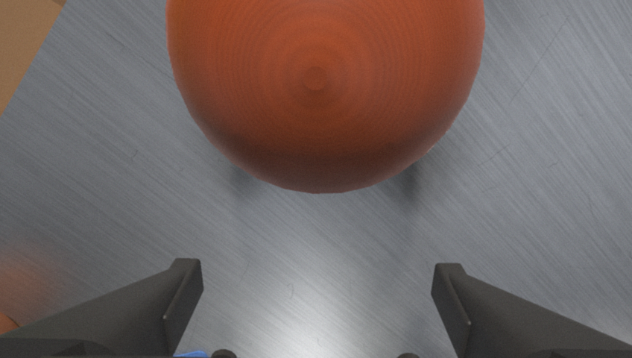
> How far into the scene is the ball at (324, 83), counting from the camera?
Somewhere near 5.3 centimeters.
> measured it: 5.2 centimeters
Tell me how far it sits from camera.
The answer is 5.2 centimeters.
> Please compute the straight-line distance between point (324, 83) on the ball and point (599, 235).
Straight line: 14.3 centimeters.
